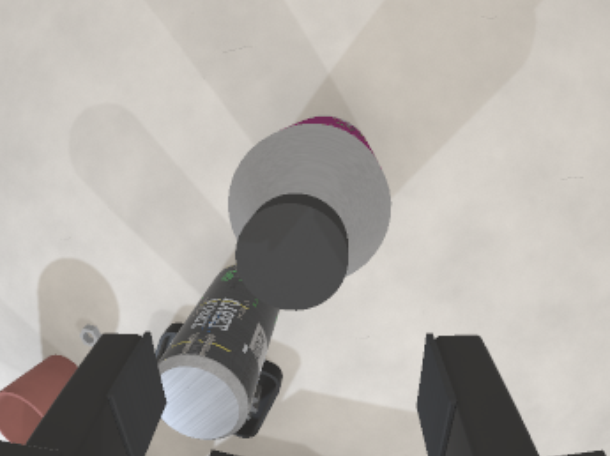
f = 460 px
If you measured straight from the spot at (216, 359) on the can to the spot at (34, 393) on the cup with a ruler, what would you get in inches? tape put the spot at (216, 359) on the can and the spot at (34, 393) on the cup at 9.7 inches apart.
9.7 inches.
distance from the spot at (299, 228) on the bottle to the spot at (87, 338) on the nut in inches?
14.6 inches.
